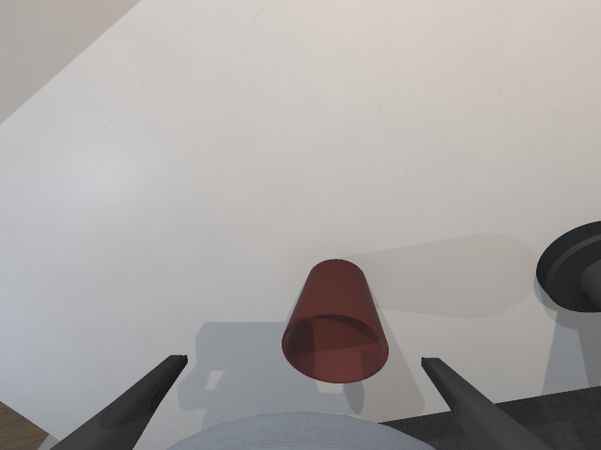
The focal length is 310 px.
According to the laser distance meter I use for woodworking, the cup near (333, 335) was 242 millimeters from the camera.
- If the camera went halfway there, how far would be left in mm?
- 121 millimeters.
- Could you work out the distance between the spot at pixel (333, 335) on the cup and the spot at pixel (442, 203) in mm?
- 125 millimeters.
